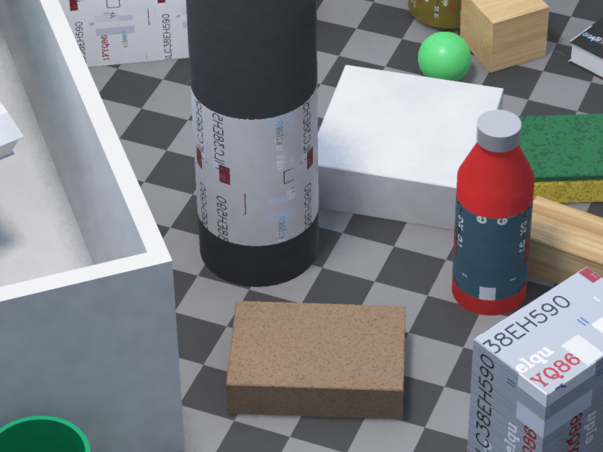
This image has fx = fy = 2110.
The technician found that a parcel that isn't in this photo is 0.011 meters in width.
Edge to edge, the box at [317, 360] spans 0.12 meters.
